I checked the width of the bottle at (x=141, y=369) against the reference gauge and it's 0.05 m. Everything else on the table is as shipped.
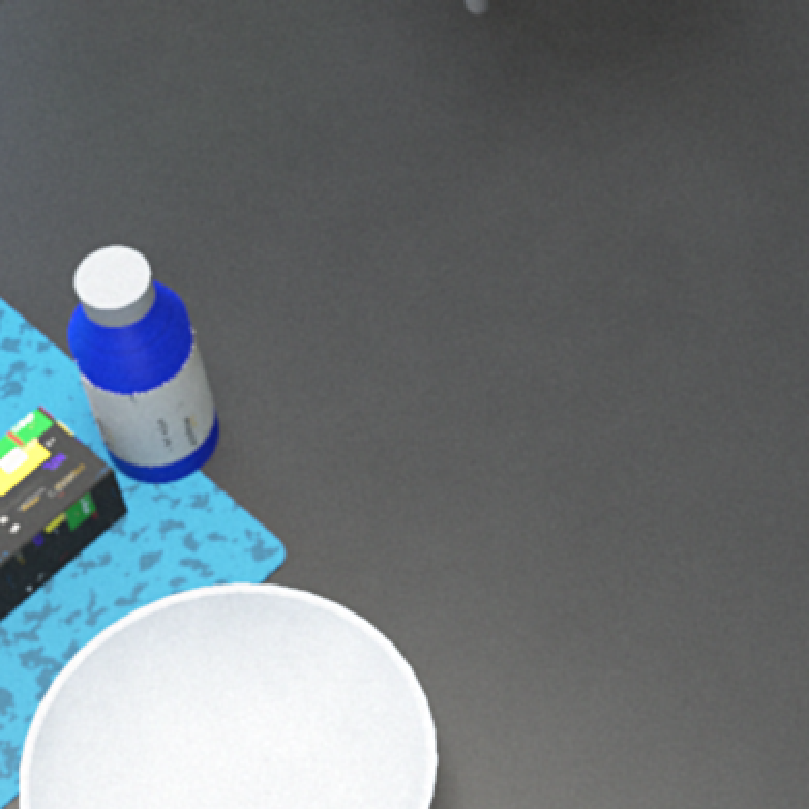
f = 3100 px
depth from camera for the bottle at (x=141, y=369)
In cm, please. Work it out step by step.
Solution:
True size = 5.0 cm (from the question)
Edge pixels: (84, 381), (197, 348)
Size in pixels = √((197 − 84)² + (381 − 348)²) = 118 px
Distance = focal length × true size ÷ size in pixels = 3100 × 5.0 ÷ 118 = 131.4 cm
